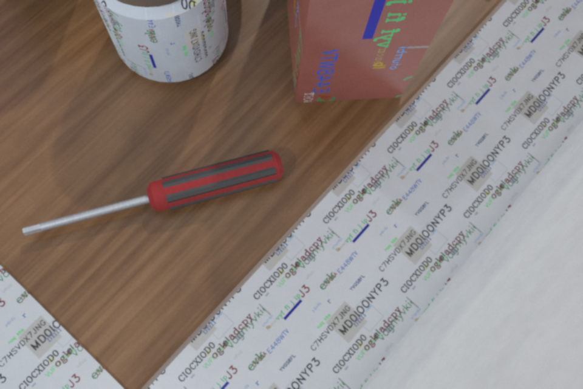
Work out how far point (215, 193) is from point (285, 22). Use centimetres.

12.8

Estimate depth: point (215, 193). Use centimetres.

35.4

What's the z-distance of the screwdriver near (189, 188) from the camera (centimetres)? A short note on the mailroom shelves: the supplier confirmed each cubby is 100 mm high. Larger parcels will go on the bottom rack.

34.8

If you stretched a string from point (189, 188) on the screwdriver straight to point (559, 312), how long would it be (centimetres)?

39.5

